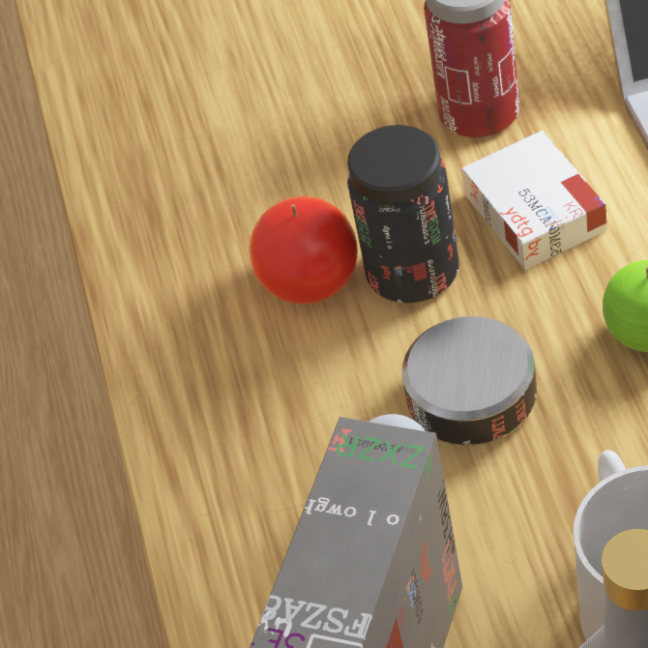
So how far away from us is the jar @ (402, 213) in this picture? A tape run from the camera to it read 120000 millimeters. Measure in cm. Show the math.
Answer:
120000 millimeters can't be right, so I'll go by the picture.
Real size ≈ 6.3 cm
Edges: (355, 223), (450, 204)
Size in the image = sqrt((450 - 355)^2 + (223 - 204)^2) = 97 px
Focal length ≈ 1880 px
Depth = focal length * real size / size in the image = 1880 * 6.3 / 97 = 122.1 cm
